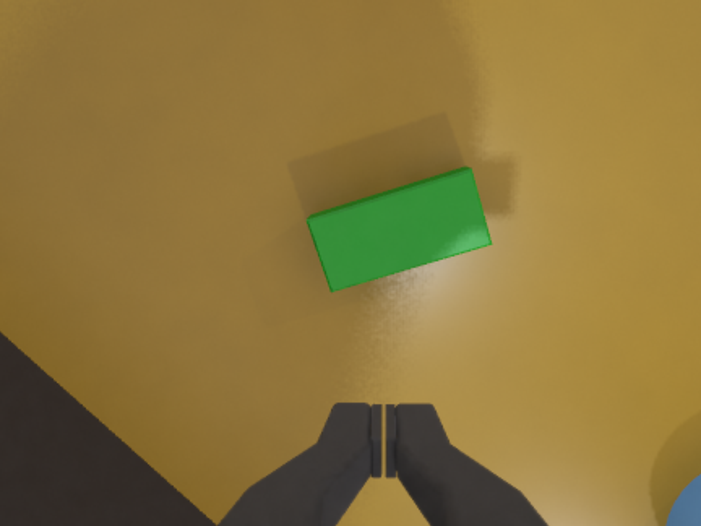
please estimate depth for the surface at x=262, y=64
0.23m

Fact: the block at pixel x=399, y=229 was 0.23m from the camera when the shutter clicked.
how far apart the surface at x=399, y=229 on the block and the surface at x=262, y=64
0.1m

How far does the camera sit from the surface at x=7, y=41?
0.24m

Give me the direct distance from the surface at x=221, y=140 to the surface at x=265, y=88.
0.03m

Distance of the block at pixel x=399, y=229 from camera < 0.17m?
nope

